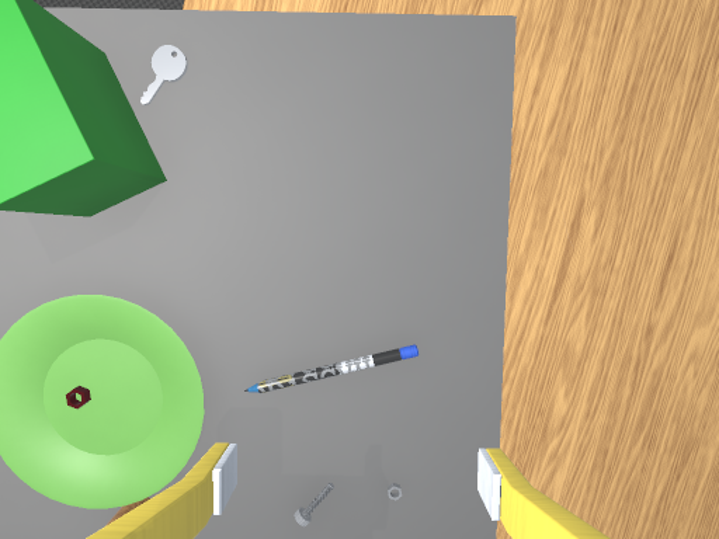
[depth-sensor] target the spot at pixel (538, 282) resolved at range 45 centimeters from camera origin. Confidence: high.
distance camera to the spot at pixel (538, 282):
45 centimeters.
